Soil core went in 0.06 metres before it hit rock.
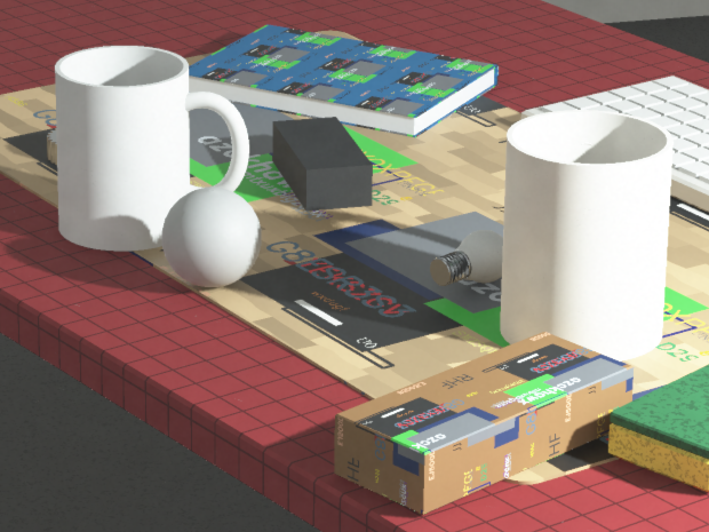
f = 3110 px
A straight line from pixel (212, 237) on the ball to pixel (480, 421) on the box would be 0.27 metres long.
